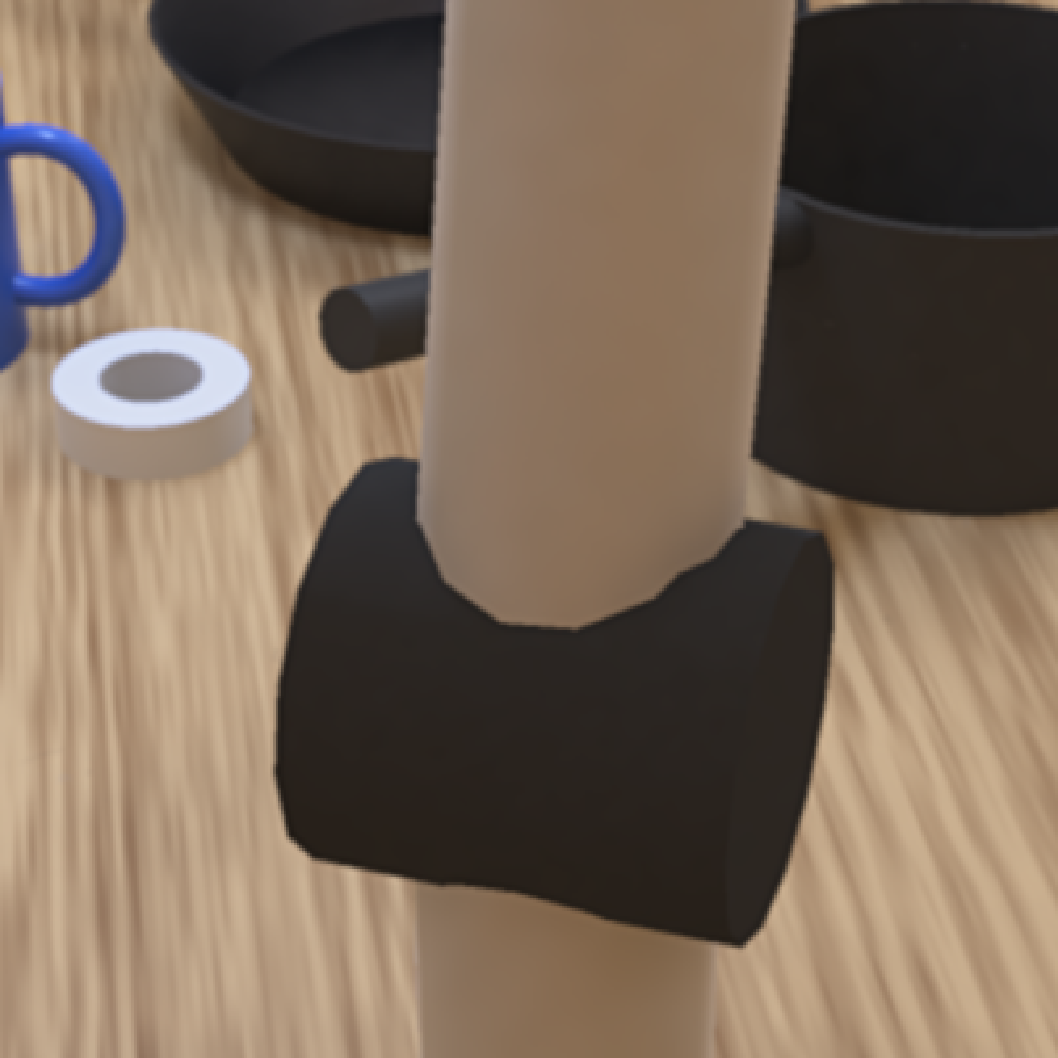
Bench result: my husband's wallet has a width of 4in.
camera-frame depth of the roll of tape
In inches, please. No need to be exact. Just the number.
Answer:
35
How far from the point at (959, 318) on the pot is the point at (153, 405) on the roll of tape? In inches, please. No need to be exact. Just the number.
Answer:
10
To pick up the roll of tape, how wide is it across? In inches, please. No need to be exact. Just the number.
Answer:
2
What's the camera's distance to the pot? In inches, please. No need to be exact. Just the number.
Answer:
34
